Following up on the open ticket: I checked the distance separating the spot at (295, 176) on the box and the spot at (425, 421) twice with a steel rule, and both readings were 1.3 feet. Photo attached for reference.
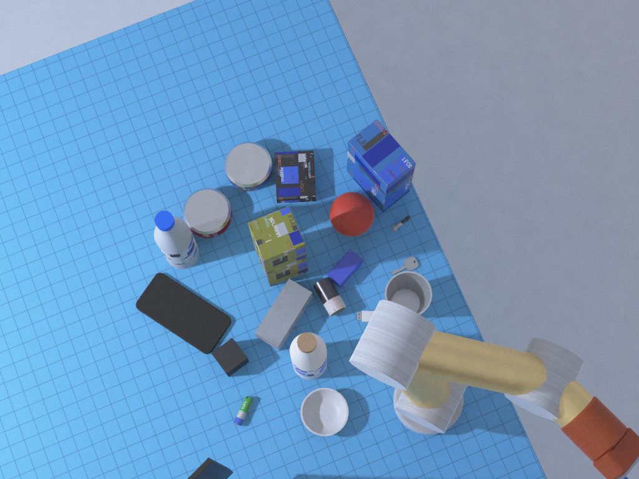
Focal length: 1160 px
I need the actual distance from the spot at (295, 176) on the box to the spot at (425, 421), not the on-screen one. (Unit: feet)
1.3

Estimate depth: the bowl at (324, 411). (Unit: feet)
5.1

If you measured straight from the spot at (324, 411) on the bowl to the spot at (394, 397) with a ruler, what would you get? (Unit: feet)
0.3

